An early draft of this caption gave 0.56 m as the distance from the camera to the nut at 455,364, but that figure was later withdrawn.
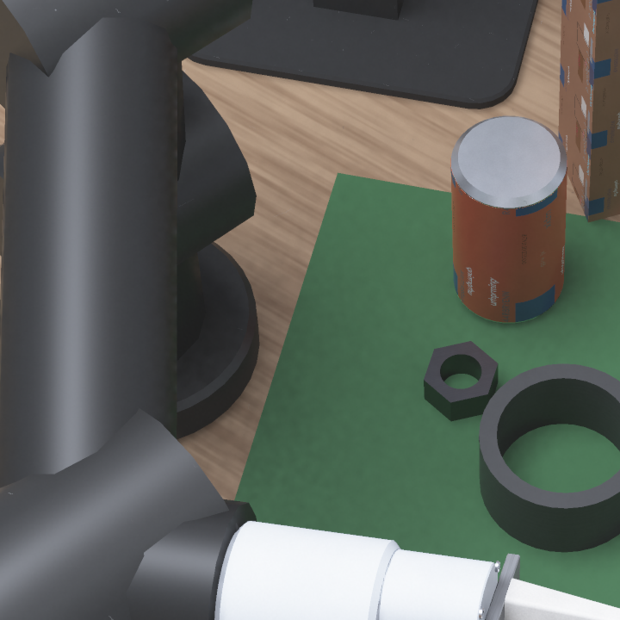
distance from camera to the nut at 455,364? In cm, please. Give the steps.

Actual span ≈ 4.2 cm
Opposite edges: (424, 381), (497, 381)
Span in the image = 497 − 424 = 73 px
Focal length ≈ 2970 px
Depth = focal length × actual span ÷ span in the image = 2970 × 4.2 ÷ 73 = 170.9 cm
